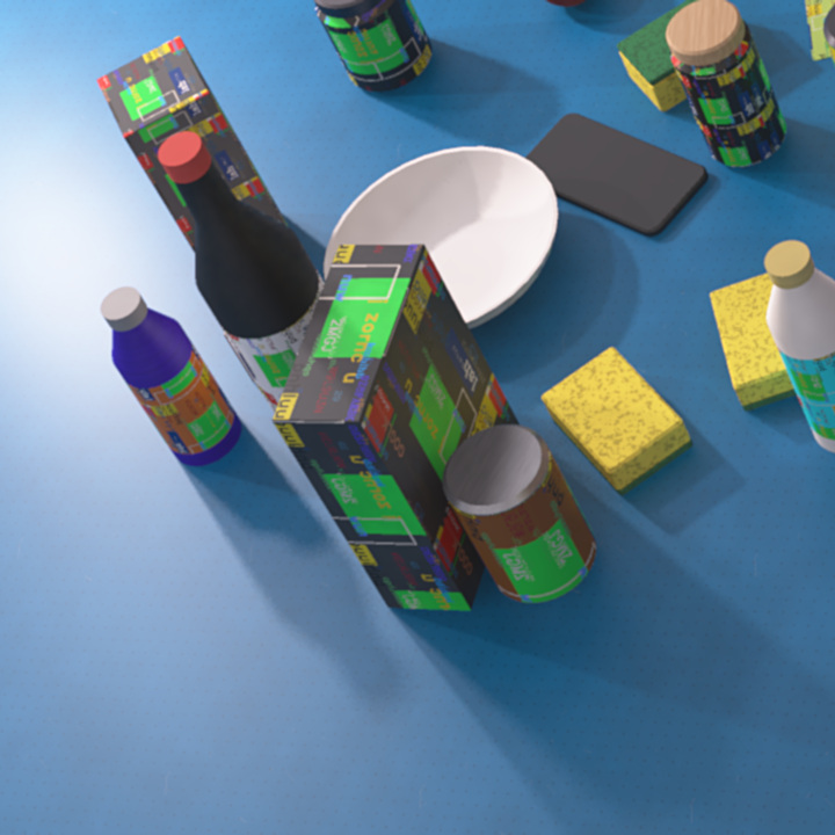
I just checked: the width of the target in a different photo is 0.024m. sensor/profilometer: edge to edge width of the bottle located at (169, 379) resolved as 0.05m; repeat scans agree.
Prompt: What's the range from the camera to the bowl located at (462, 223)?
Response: 2.28m

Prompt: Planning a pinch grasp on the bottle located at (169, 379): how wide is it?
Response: 0.05m

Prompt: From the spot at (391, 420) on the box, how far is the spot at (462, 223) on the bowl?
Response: 0.35m

